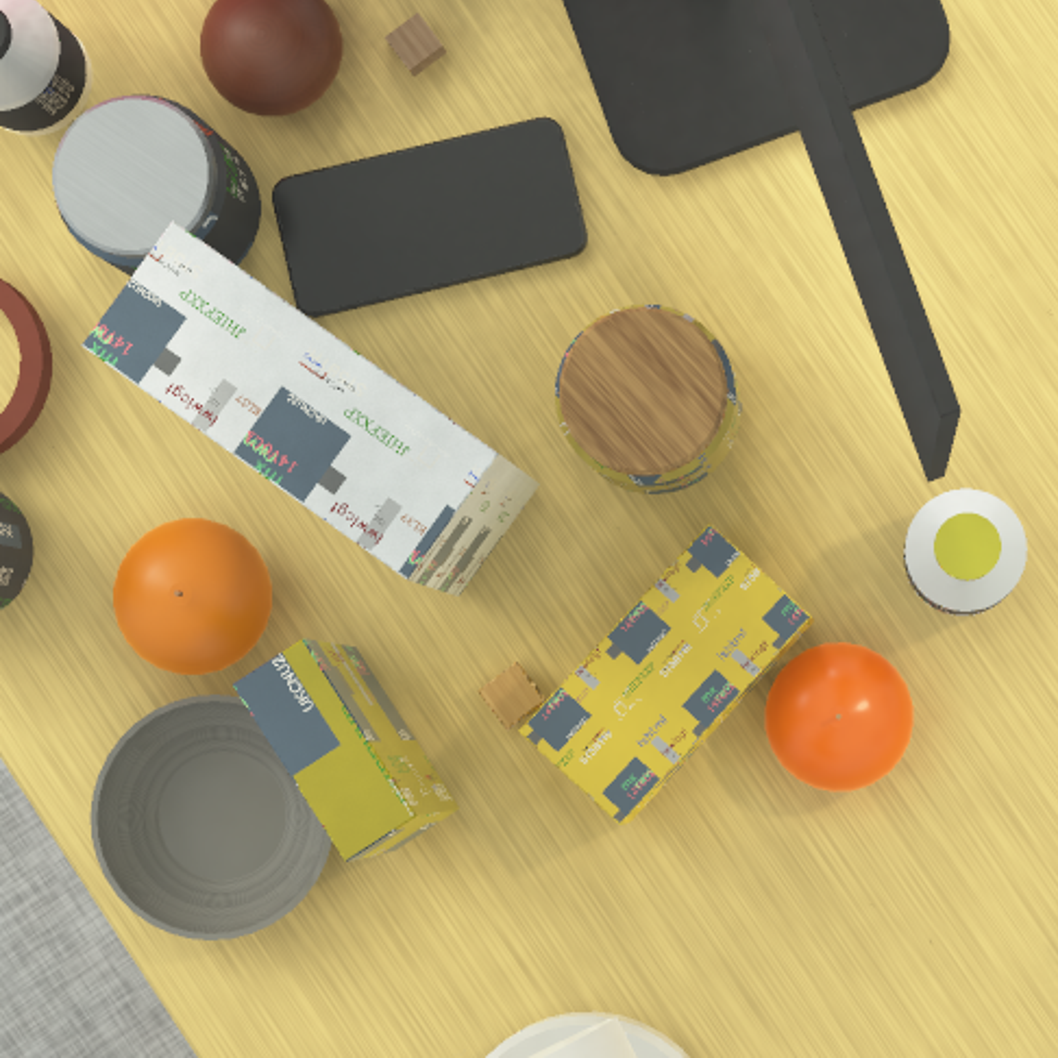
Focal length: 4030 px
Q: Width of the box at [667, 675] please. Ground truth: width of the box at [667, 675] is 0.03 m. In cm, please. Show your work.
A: True size = 3.0 cm (as stated)
There's nothing to calculate: the width is 3.0 cm.
